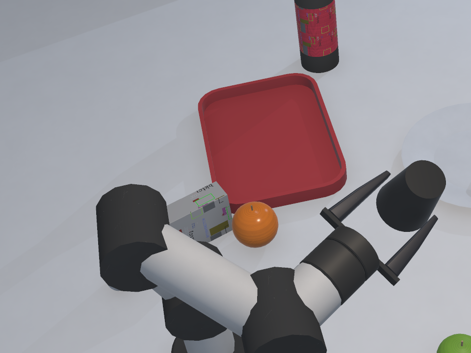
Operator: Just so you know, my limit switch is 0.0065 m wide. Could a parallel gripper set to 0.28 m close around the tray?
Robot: yes
